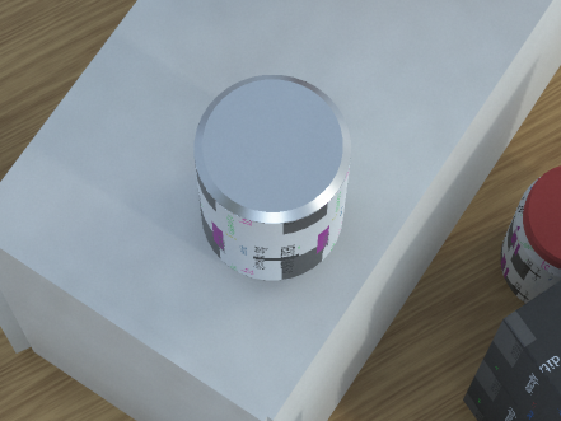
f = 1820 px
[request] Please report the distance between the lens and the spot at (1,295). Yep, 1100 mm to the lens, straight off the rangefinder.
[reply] 1100 mm
